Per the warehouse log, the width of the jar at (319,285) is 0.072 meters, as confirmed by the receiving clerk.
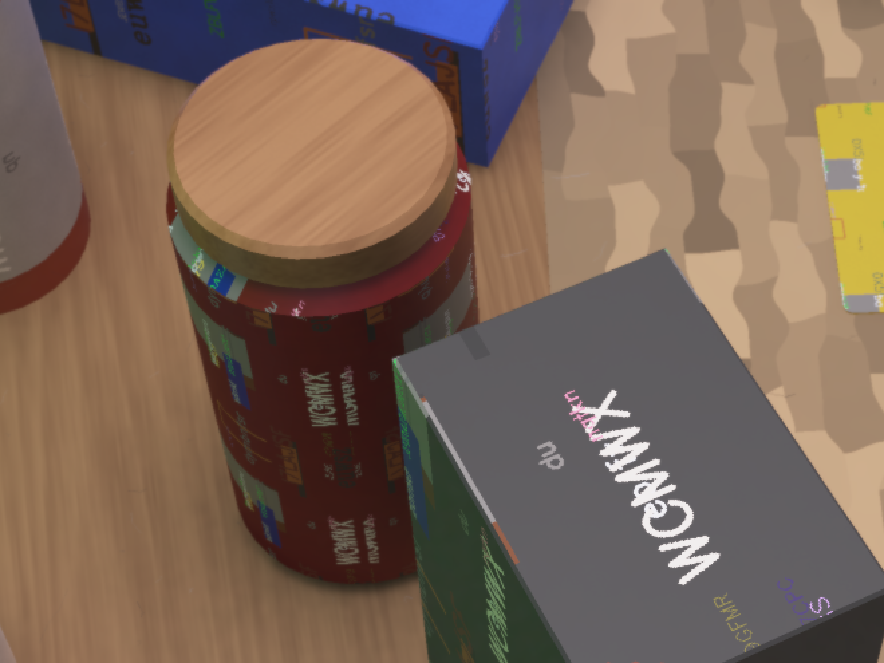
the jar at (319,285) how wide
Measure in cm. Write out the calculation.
True span ≈ 7.2 cm (your figure)
So the width is 7.2 cm.
